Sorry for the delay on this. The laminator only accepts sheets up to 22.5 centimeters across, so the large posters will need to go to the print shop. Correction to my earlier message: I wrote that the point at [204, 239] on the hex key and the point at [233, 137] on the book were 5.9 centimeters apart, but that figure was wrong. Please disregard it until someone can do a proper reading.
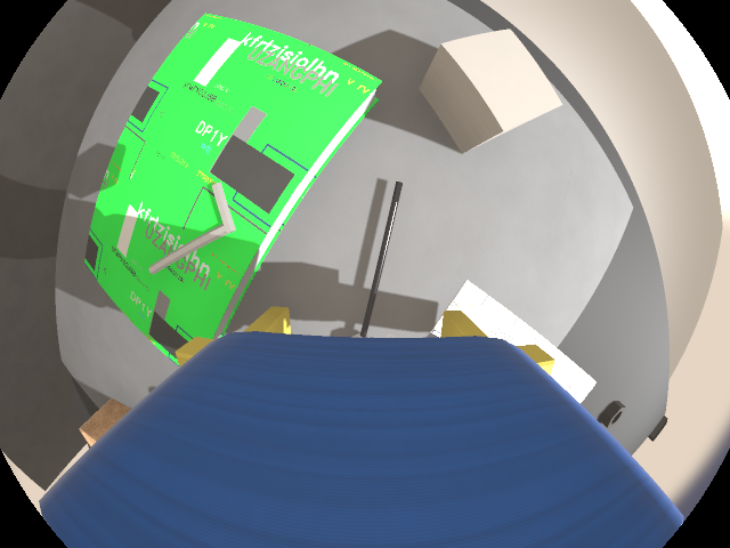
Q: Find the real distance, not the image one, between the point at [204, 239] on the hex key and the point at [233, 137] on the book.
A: About 5 centimeters.
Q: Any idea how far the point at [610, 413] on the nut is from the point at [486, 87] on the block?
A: About 36.6 centimeters.
